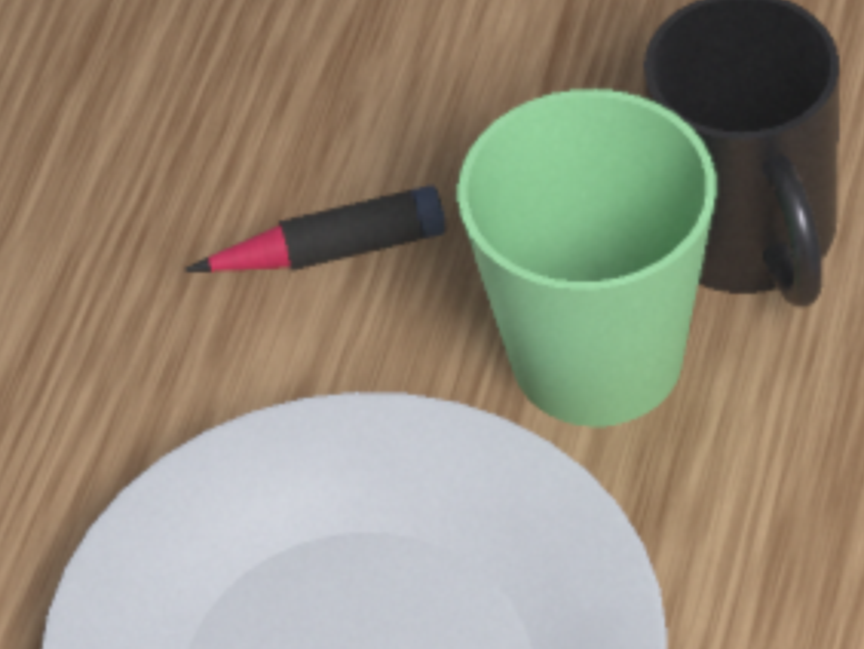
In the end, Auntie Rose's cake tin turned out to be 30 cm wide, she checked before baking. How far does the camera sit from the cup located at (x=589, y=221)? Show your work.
Actual size ≈ 11.4 cm
Edge pixels: (555, 93), (656, 405)
Apparent size = √((656 - 555)² + (405 - 93)²) = 328 px
Focal length ≈ 3850 px
Distance from the camera = focal length · actual size / apparent size = 3850 · 11.4 / 328 = 133.8 cm
